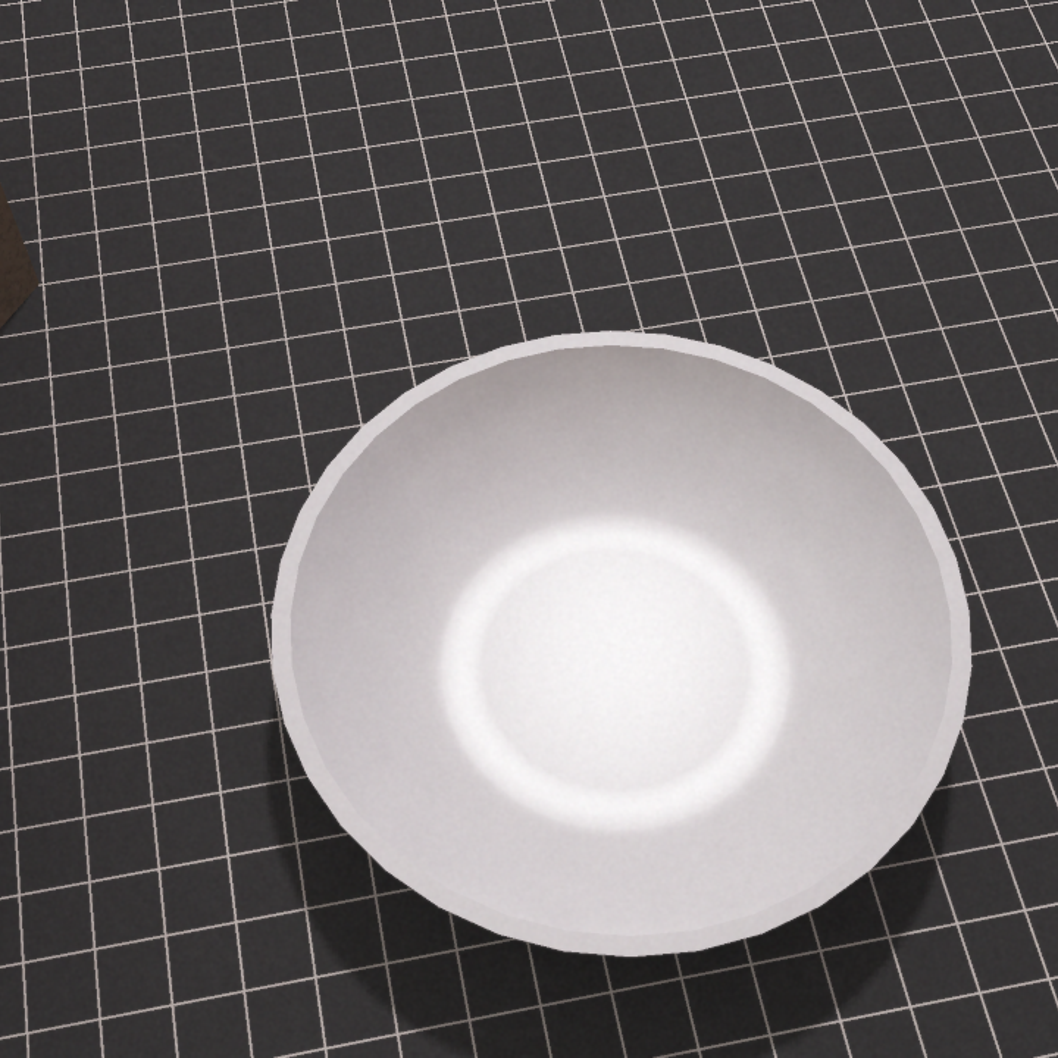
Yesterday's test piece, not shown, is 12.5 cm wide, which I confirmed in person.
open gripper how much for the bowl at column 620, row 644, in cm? 10.8 cm.
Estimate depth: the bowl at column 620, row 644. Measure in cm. 29.7 cm.
